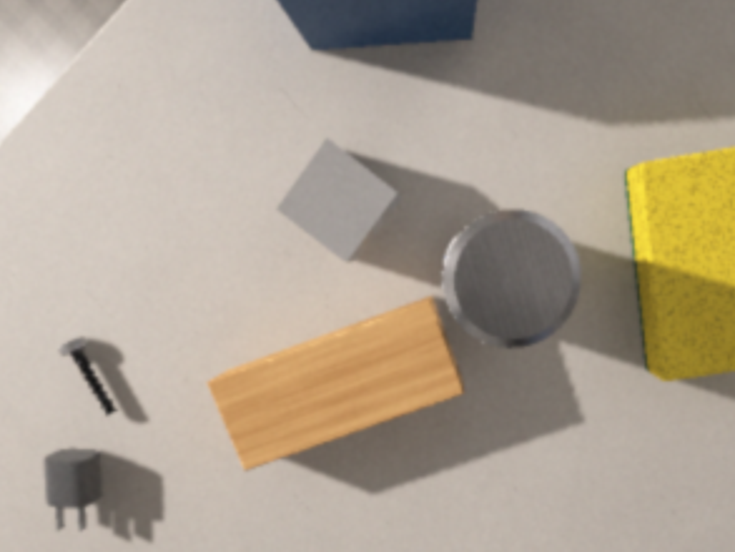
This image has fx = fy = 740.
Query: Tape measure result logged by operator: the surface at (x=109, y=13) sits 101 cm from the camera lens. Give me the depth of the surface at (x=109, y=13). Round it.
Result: Seen from the camera, the surface at (x=109, y=13) lies at a depth of 101 cm.
